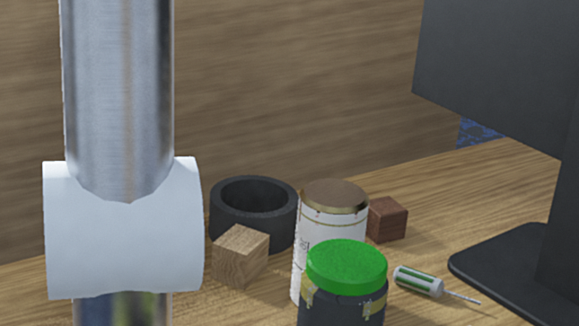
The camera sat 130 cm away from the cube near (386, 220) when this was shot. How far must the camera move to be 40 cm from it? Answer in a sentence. Going by the figure you gave, it's 90 cm.
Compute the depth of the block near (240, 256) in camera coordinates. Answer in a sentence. The distance from the camera to the block near (240, 256) is 116.9 cm.
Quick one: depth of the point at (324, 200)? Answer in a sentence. In camera coordinates, the point at (324, 200) has a depth of 109.4 cm.
